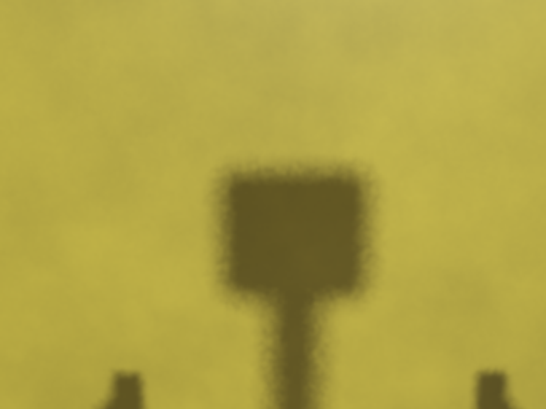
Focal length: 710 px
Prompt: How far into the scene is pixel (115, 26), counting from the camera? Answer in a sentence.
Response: The camera is 19.2 cm from pixel (115, 26).

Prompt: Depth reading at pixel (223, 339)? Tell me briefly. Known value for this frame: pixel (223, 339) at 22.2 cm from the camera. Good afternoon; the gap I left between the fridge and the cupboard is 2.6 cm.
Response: 22.2 cm.

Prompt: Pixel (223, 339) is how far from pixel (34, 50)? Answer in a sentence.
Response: It comes to 10.2 cm.

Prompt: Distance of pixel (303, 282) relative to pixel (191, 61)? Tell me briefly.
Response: 7.2 cm

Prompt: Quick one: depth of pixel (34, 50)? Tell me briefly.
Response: 19.6 cm.

